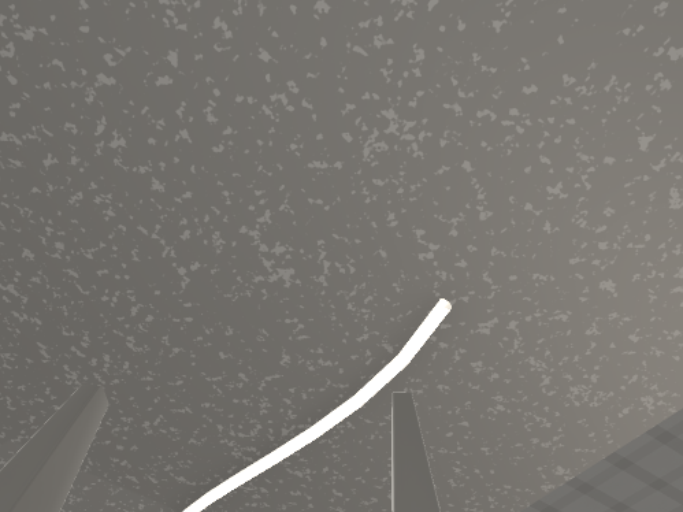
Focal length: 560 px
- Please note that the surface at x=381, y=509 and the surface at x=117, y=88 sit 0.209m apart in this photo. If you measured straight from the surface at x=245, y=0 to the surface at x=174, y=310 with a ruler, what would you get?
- ~0.111m.
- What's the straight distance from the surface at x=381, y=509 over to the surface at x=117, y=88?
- 0.209m.
